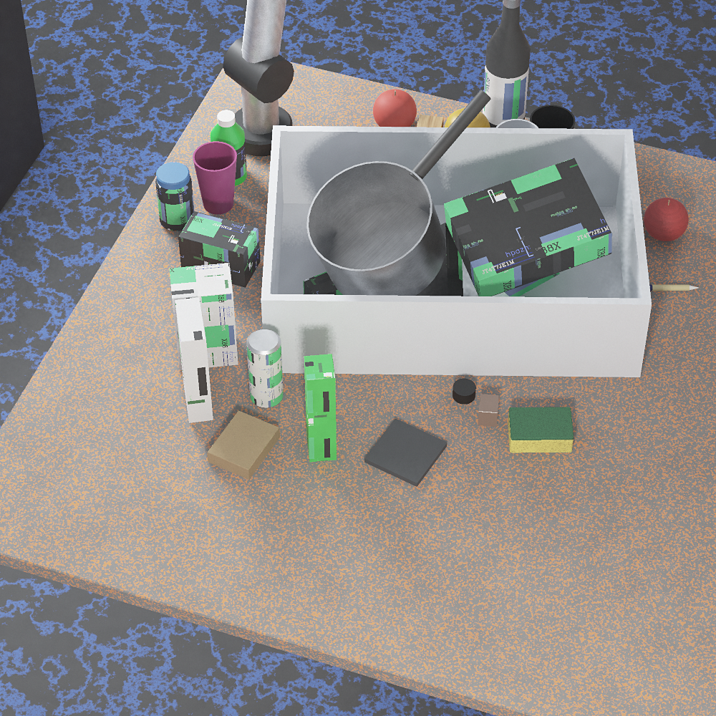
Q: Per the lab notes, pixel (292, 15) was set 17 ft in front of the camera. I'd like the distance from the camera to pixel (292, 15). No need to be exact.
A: 17 ft
